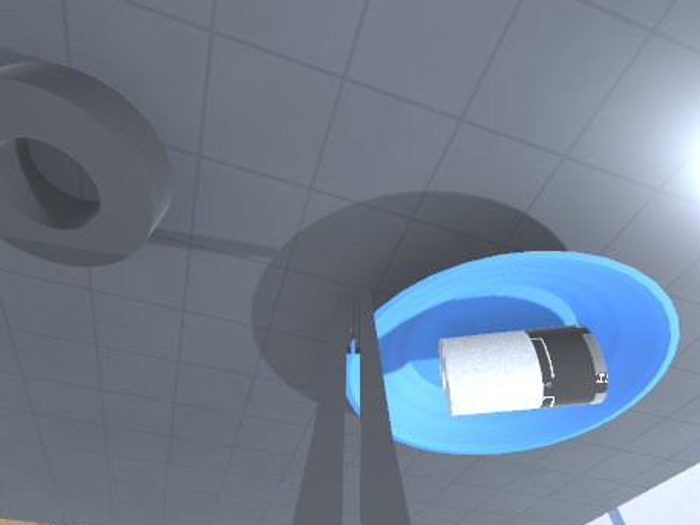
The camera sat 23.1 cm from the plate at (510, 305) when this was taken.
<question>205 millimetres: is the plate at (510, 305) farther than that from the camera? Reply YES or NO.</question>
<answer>YES.</answer>
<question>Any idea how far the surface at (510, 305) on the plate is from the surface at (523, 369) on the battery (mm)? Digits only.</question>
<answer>38</answer>
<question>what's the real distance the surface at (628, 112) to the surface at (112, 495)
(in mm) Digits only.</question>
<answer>529</answer>
